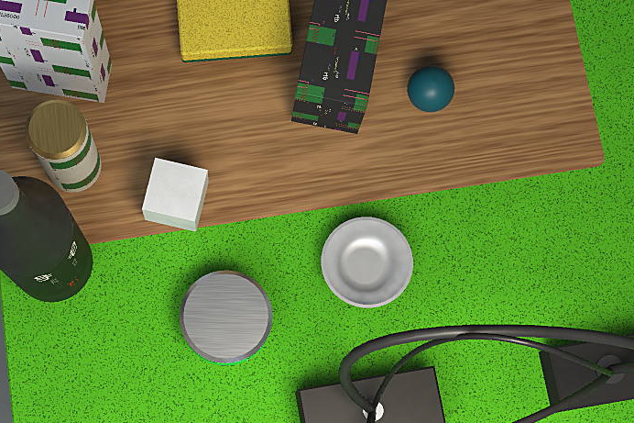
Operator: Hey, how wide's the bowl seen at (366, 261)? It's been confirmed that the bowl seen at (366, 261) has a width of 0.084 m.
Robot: 0.084 m.
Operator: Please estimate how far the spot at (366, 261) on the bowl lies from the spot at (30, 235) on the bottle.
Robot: 0.358 m.
